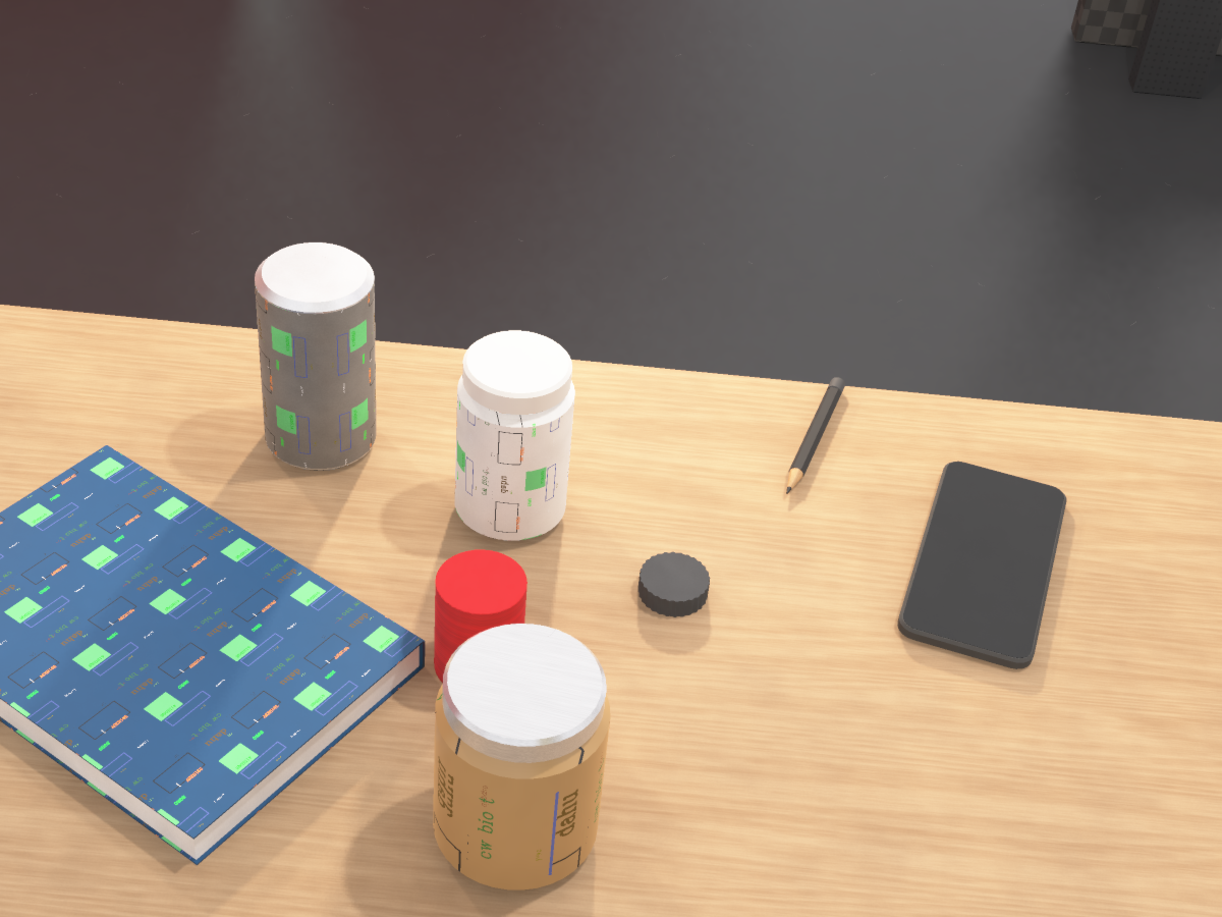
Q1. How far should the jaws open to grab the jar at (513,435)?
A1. I'd say 6.3 cm.

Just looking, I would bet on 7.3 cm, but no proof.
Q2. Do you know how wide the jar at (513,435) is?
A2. 6.3 cm, roughly.

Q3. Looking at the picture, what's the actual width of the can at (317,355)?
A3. Something like 6.4 cm.

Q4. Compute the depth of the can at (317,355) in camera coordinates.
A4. Roughly 97.8 cm.

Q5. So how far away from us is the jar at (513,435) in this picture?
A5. Roughly 94.6 cm from the viewpoint.

